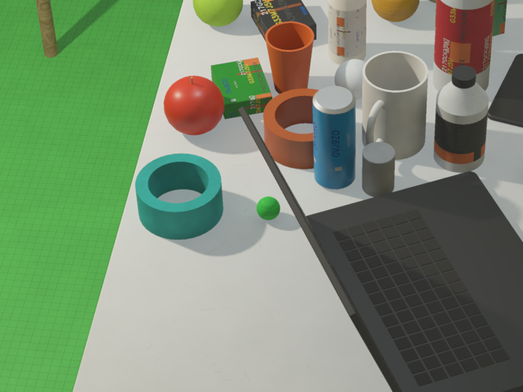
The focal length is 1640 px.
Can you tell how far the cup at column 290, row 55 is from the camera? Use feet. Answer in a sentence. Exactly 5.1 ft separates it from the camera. Measured from the camera, the cup at column 290, row 55 is 5.1 ft away.
